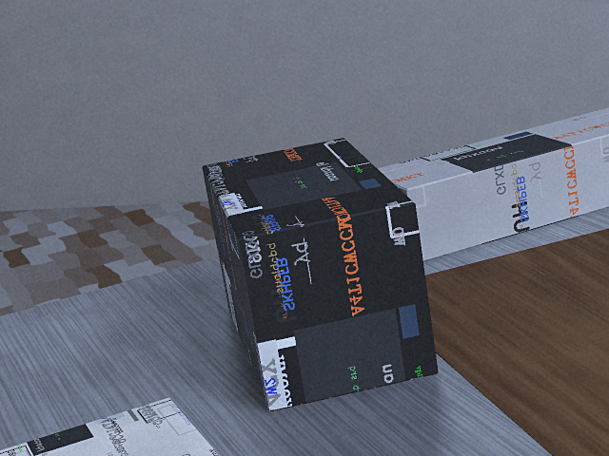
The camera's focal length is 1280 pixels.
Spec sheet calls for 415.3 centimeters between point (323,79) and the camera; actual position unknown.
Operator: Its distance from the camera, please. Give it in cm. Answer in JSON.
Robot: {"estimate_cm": 320.2}
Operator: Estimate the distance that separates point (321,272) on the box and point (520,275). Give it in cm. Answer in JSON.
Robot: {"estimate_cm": 14.1}
